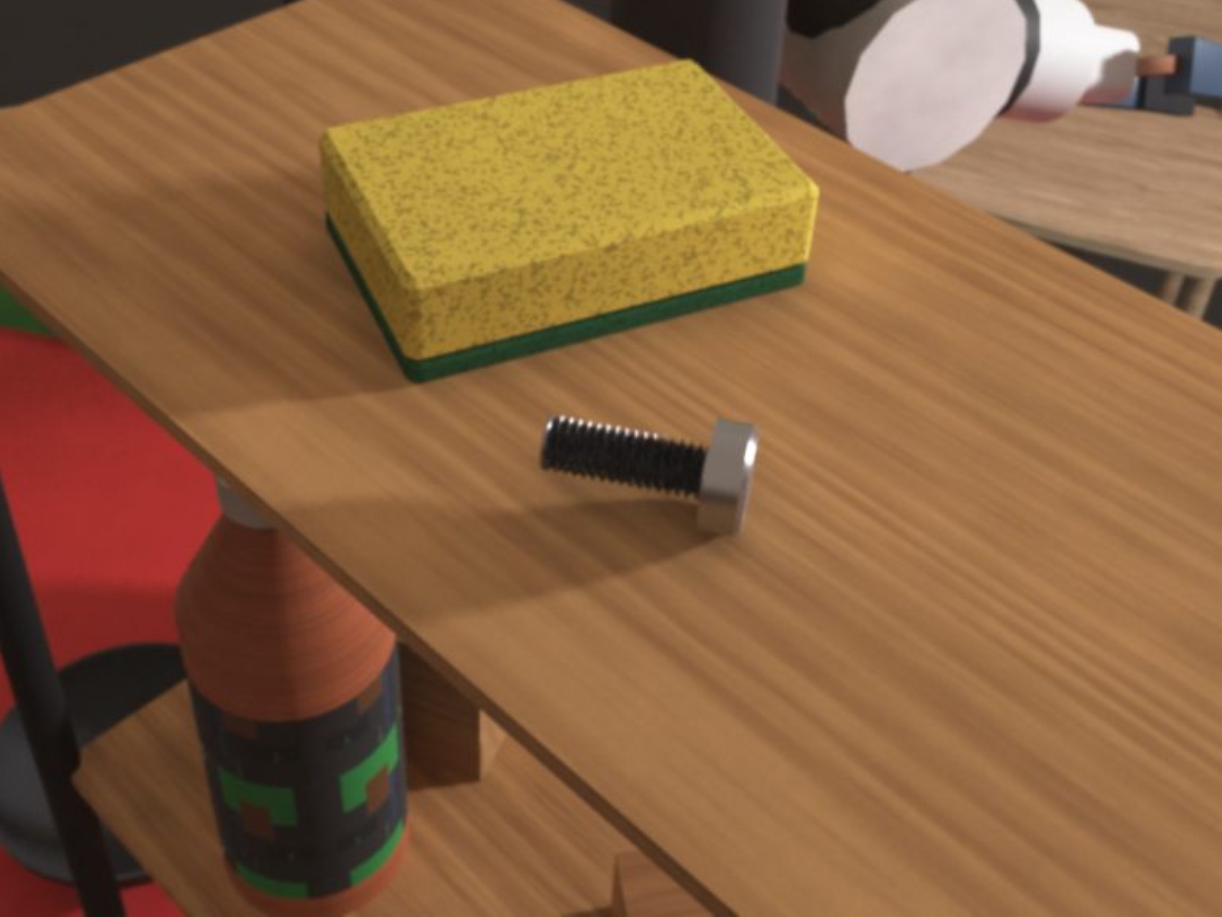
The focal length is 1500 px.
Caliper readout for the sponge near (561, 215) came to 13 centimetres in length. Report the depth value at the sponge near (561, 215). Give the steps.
Real span = 13.0 cm (as stated)
Edge pixels: (346, 263), (779, 151)
Apparent span = sqrt((779 - 346)^2 + (263 - 151)^2) = 447 px
Distance from the camera = focal length * real span / apparent span = 1500 * 13.0 / 447 = 43.6 cm
